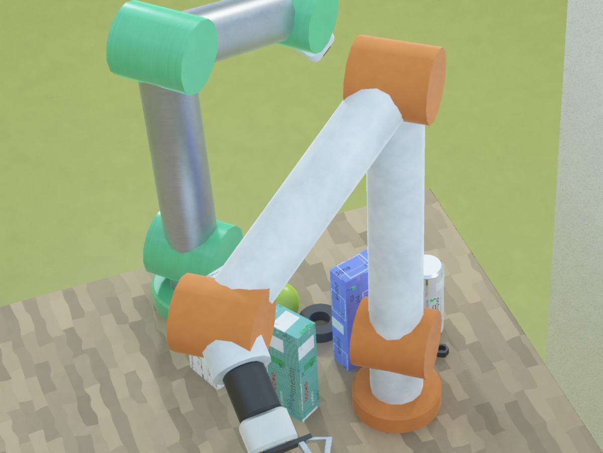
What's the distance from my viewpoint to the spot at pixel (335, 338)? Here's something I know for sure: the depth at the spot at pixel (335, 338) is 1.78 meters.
1.78 meters
